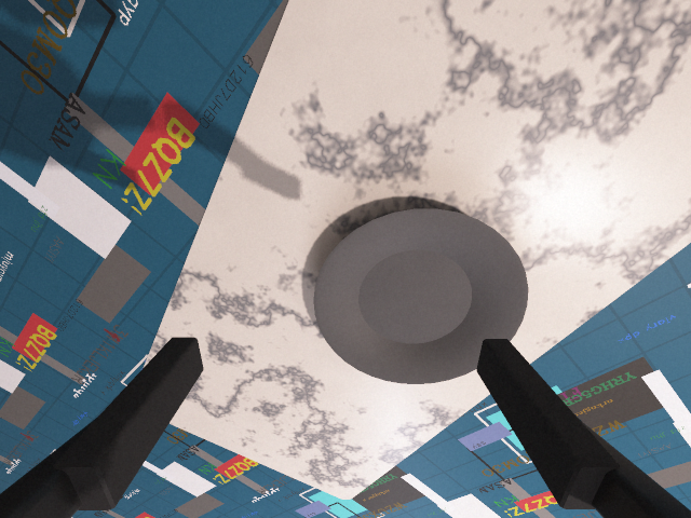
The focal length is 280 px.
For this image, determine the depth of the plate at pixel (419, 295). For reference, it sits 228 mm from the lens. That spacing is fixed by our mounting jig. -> 228 mm
